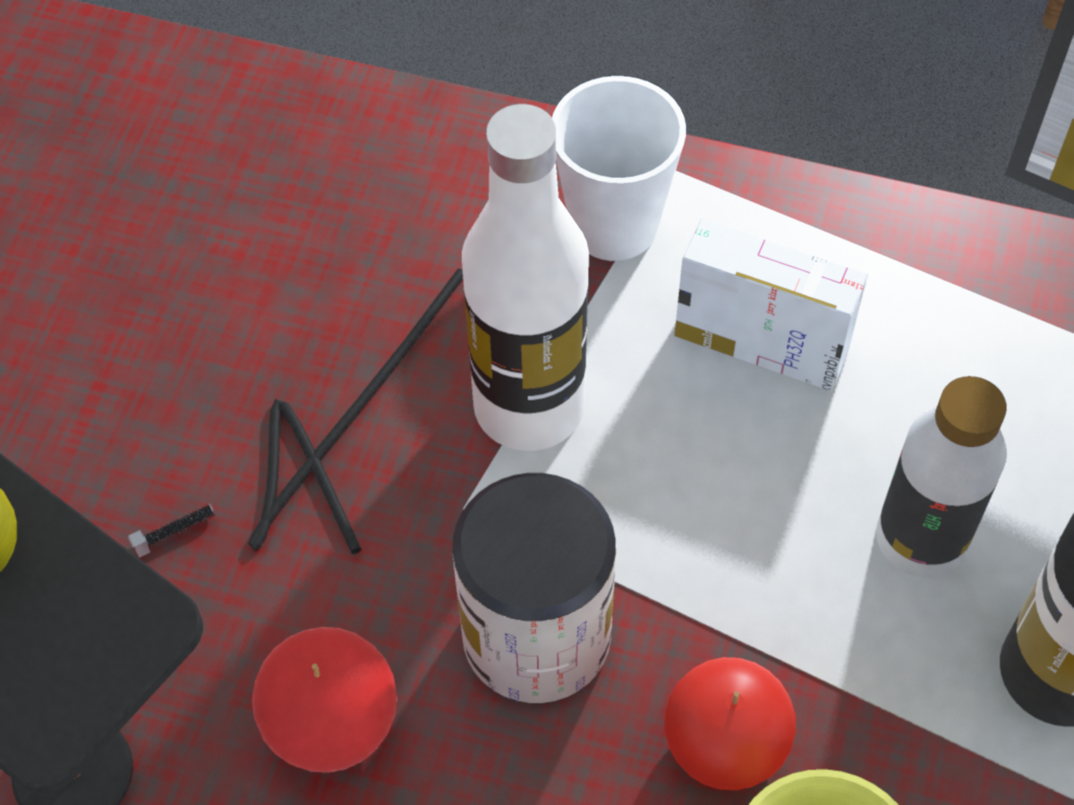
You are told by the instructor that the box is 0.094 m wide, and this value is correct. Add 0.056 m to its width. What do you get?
0.15 m

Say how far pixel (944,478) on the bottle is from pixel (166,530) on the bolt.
about 0.393 m

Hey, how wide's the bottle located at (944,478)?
about 0.046 m

